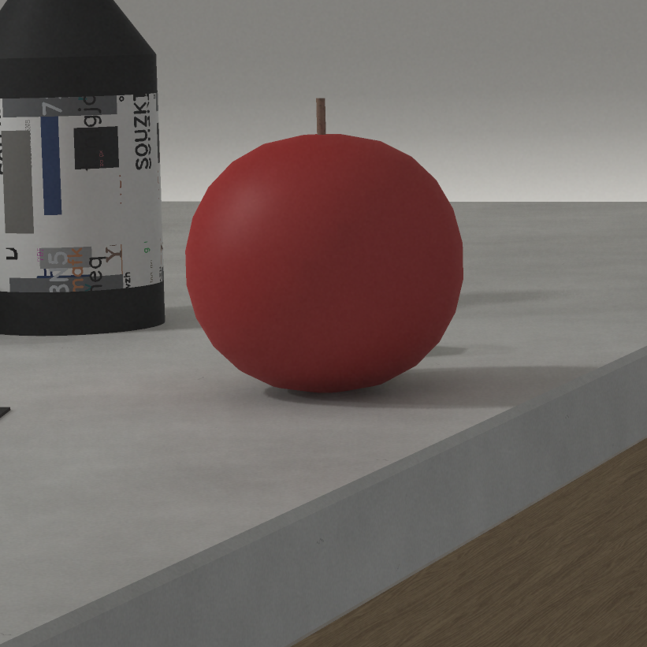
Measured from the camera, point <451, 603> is 363.1cm away.
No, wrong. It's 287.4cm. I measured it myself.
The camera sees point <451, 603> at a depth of 287.4cm.
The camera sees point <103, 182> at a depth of 68.6cm.
